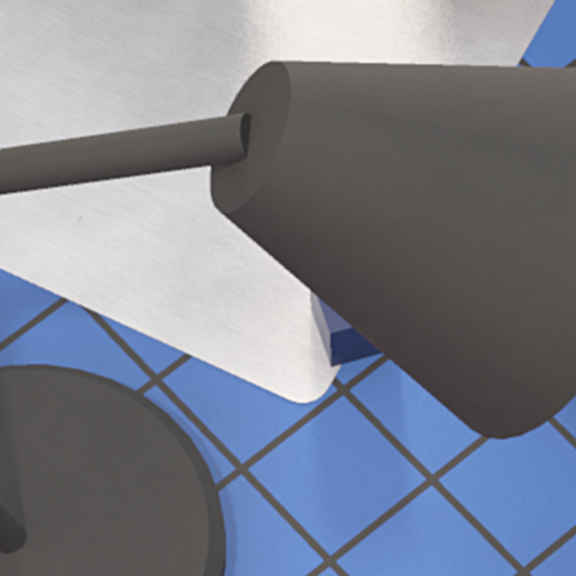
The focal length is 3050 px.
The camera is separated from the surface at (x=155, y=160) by 0.76 m.
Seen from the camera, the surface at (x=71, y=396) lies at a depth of 1 m.
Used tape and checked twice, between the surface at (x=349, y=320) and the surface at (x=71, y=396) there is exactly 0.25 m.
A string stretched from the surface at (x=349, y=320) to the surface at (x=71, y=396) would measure 0.25 m.
